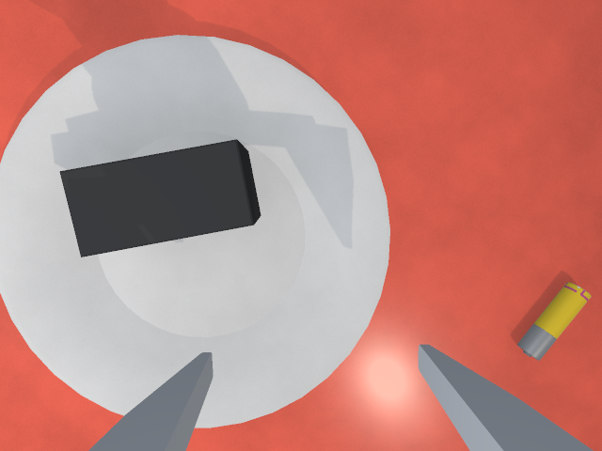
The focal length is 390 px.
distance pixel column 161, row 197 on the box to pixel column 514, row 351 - 23.1 cm.
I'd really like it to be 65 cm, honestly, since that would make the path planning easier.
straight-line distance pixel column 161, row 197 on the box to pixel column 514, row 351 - 23.1 cm.
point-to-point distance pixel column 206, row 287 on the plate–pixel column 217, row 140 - 8.6 cm.
